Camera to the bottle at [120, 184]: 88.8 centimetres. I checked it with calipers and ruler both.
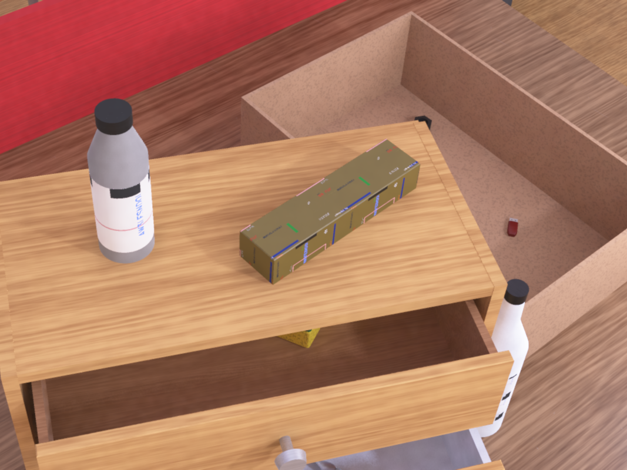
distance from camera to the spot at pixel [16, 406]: 90.7 centimetres.
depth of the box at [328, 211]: 97.3 centimetres.
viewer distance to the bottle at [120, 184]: 88.8 centimetres.
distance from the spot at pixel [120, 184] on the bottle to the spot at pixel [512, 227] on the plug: 108.4 centimetres.
